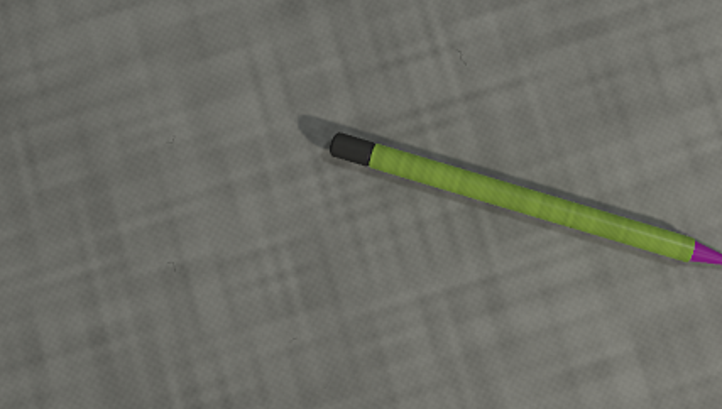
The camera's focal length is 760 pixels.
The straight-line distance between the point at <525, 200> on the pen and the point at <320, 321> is 7.2 cm.
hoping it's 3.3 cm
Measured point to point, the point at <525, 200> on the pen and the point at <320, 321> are 7.2 cm apart.
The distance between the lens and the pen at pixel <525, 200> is 22.5 cm.
